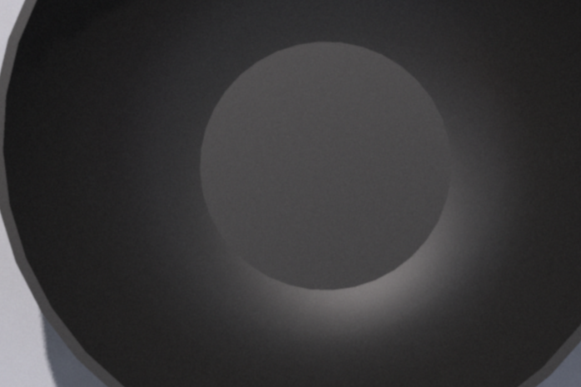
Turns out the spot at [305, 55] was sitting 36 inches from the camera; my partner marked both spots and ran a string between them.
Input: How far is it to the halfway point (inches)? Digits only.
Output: 18
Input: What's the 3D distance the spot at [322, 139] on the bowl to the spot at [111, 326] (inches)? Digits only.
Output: 3.5
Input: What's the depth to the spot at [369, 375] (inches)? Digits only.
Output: 34.9
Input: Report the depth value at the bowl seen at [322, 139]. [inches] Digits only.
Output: 35.9
